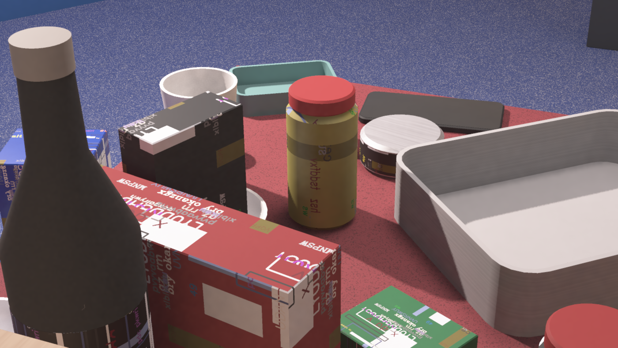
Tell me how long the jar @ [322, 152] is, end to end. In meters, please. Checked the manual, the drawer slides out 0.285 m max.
0.138
